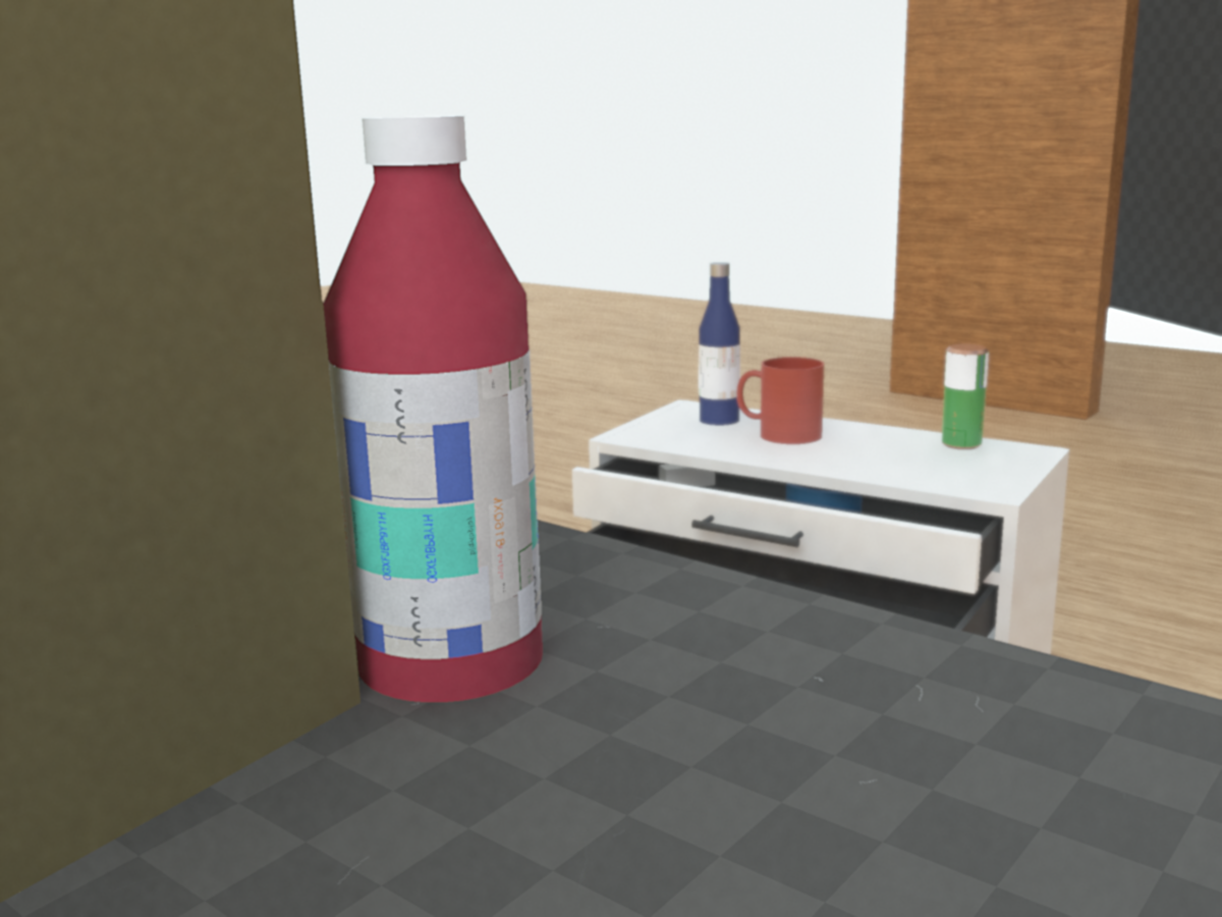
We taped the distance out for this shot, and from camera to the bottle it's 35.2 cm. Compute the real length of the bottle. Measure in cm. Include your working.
Depth = 35.2 cm, as given
Edges: (416, 116), (444, 701)
Size in the image = √((444 − 416)² + (701 − 116)²) = 586 px
Focal length ≈ 1190 px
Actual size = depth × size in the image ÷ focal length = 35.2 × 586 ÷ 1190 = 17.3 cm
